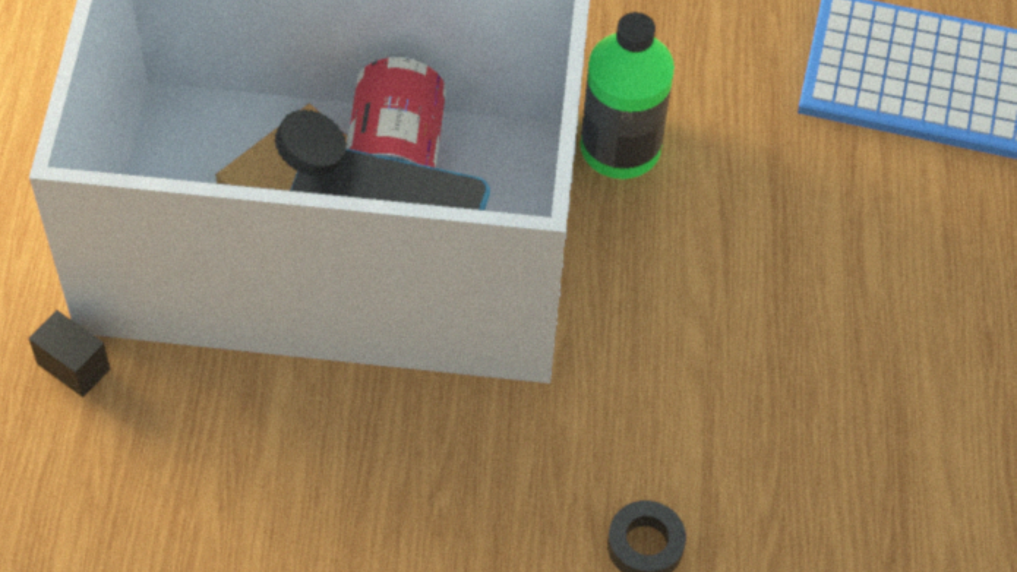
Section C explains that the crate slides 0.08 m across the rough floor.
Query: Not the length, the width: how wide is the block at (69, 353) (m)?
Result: Edge to edge, the block at (69, 353) spans 0.04 m.
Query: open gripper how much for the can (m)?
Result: Edge to edge, the can spans 0.07 m.
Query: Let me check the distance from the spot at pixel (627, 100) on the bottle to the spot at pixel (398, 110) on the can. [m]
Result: A straight line from the spot at pixel (627, 100) on the bottle to the spot at pixel (398, 110) on the can would be 0.18 m long.
